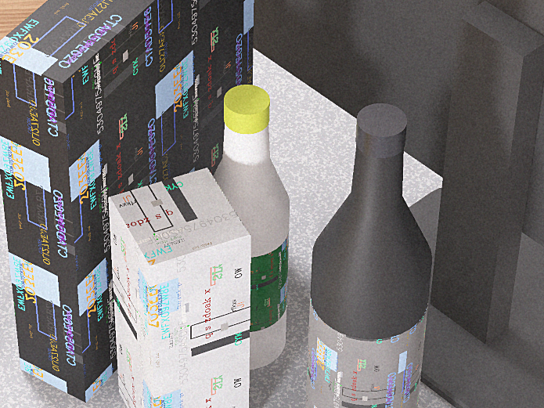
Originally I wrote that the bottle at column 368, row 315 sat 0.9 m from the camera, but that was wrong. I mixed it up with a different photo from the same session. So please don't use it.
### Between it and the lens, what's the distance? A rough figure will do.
1.2 m

